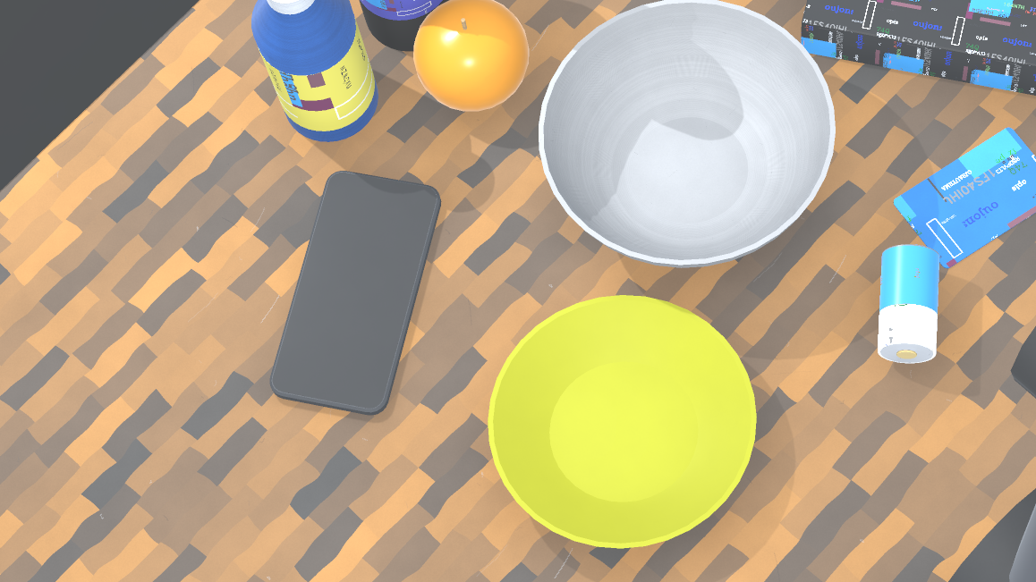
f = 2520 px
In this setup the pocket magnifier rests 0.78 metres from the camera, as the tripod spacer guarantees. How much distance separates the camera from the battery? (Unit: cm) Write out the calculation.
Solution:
Real span ≈ 3.2 cm
Opposite edges: (879, 302), (936, 304)
Span in pixels = √((936 − 879)² + (304 − 302)²) = 57 px
Distance = focal length × real span ÷ span in pixels = 2520 × 3.2 ÷ 57 = 141.5 cm
